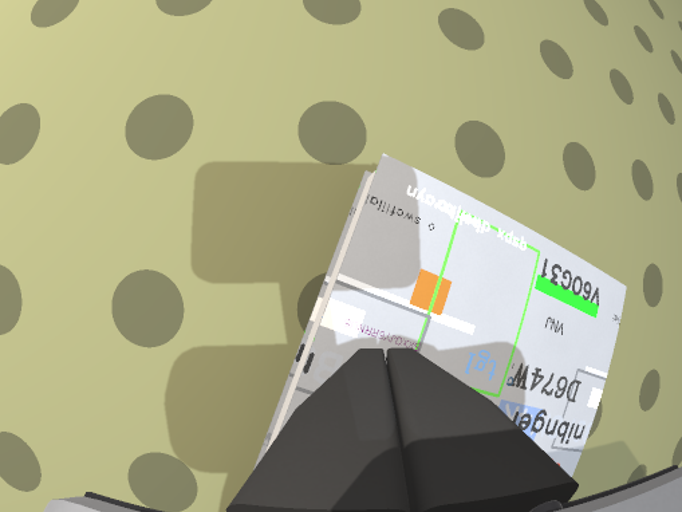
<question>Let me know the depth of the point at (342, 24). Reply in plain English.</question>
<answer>Its depth is about 0.129 m.</answer>
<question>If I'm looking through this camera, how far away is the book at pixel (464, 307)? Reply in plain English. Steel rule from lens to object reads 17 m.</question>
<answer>Roughly 0.11 m. The 17 m figure must have the wrong number or unit.</answer>
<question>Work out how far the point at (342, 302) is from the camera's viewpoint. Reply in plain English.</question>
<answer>It's 0.102 m away.</answer>
